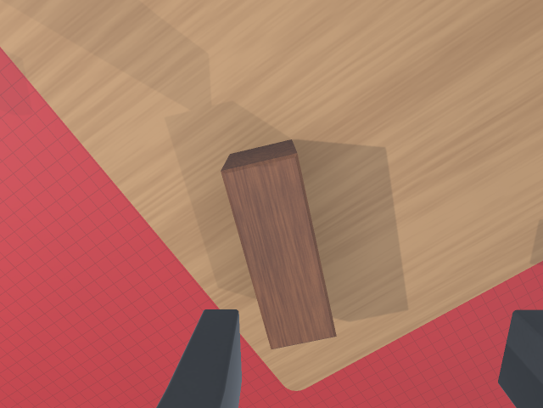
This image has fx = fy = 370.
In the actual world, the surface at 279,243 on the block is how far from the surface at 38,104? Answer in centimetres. ~14.3 centimeters.
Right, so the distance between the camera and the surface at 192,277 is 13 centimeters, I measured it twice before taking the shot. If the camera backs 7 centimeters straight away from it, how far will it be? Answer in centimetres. 20 centimeters.
